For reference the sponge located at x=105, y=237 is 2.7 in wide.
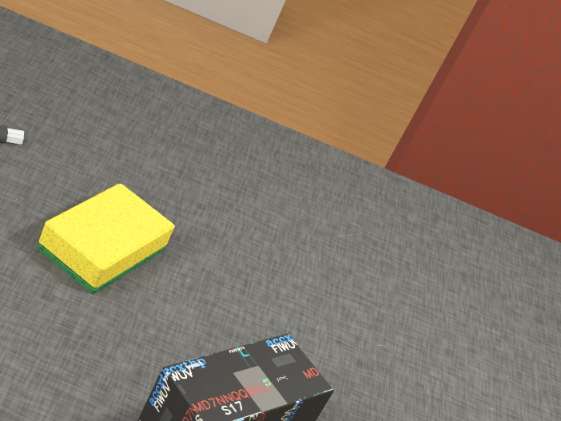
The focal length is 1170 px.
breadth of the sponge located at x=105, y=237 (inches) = 2.7
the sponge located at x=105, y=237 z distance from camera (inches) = 36.7
